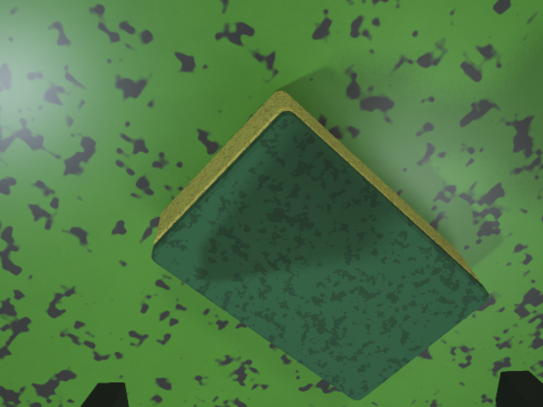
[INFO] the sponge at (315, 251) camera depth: 6.6 inches
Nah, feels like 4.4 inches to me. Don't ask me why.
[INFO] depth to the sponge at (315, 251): 6.6 inches
